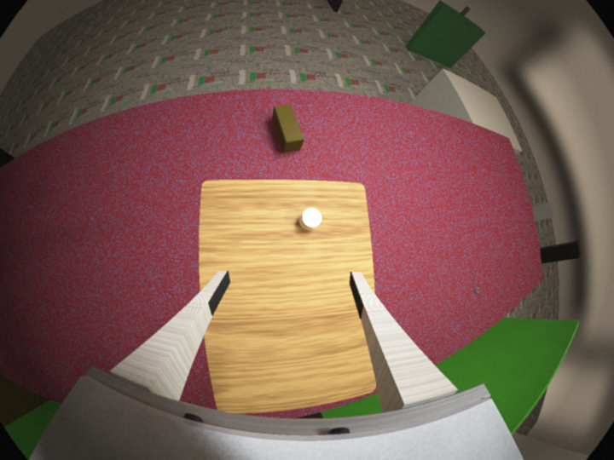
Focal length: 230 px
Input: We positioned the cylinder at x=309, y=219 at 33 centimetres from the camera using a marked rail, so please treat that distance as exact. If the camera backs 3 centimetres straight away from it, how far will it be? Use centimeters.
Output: 36 centimetres
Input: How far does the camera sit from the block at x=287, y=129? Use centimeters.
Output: Approximately 33.7 centimetres
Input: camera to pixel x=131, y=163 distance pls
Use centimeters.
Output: Approximately 30.2 centimetres
